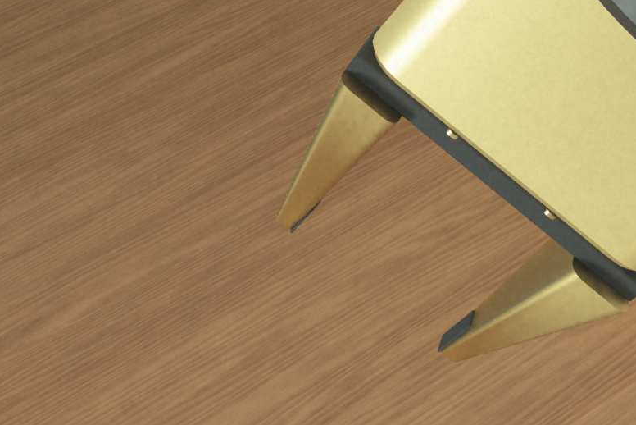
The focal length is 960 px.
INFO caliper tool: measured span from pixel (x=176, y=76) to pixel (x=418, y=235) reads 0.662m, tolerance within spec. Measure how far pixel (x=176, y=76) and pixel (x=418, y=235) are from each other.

0.662m.

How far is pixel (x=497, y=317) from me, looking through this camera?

0.294m.

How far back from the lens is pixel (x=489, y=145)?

0.263m.

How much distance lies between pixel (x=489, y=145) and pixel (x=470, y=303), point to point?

1.207m.

